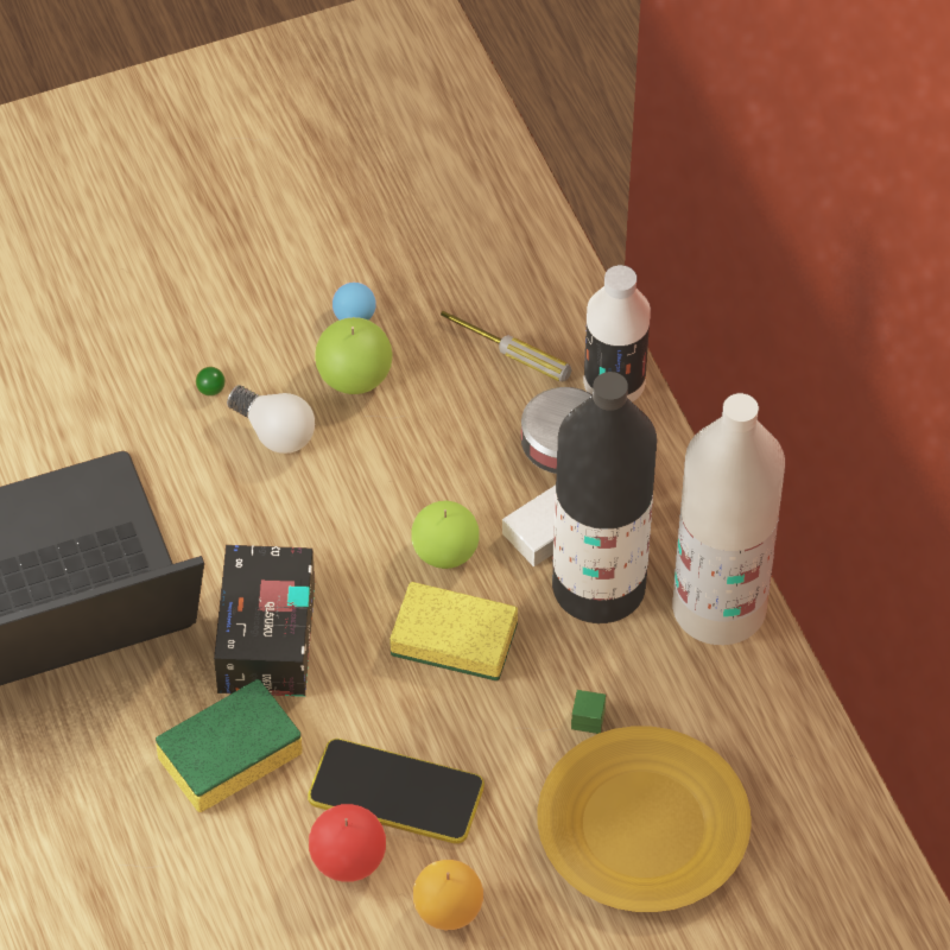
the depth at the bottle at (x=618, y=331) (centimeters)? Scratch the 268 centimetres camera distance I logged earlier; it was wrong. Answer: 343 centimetres
